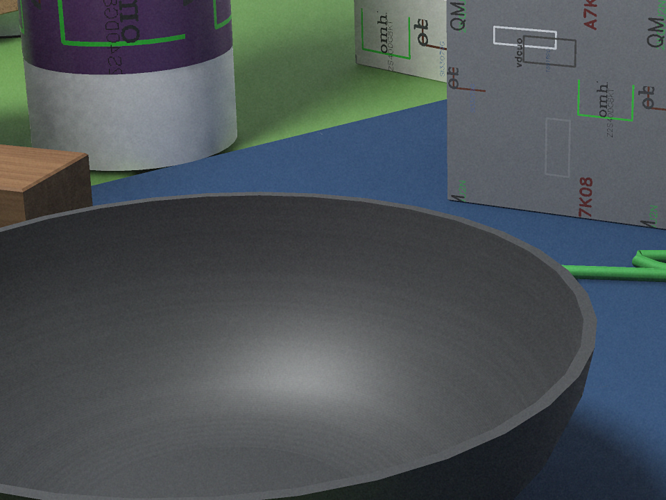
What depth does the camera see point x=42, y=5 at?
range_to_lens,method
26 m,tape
It looks closer to 25.9 inches, so I'd double-check that 26 m.
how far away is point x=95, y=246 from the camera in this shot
18 inches
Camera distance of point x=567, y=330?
15.4 inches
